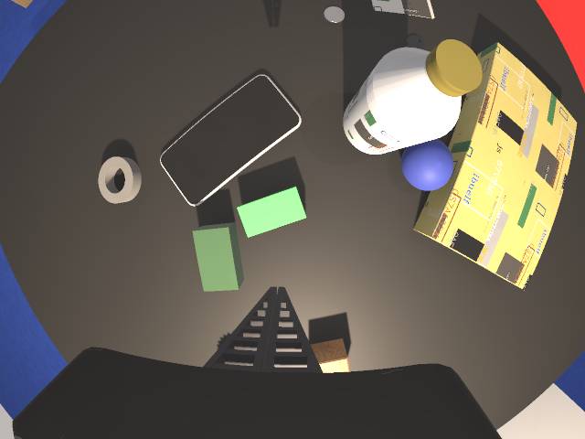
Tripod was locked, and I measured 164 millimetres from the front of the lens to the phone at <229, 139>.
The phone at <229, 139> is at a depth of 164 millimetres.
